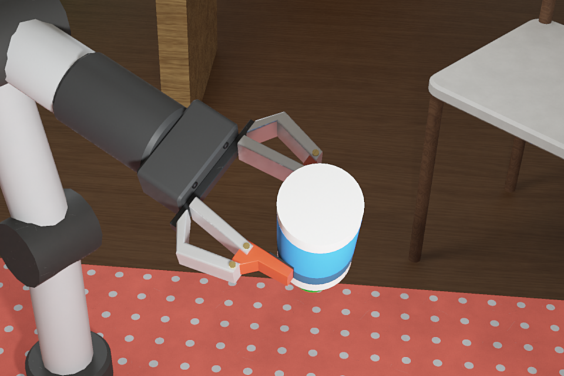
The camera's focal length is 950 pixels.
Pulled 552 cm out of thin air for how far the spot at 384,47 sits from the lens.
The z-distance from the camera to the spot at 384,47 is 293 cm.
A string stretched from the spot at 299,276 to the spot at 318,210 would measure 8 cm.
